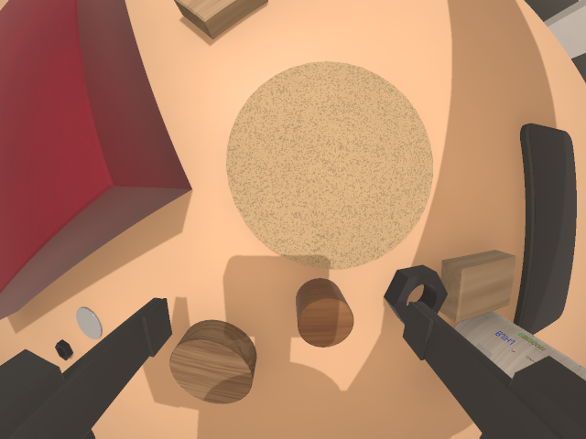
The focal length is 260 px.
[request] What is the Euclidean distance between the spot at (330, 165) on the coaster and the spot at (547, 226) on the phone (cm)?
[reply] Straight line: 15.2 cm.
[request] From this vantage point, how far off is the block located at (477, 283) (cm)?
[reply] Looks like 9.7 cm.
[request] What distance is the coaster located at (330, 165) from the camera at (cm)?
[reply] That's 10.6 cm.
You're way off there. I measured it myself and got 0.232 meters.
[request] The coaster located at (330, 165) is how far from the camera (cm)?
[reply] That's given as 23.2 cm.
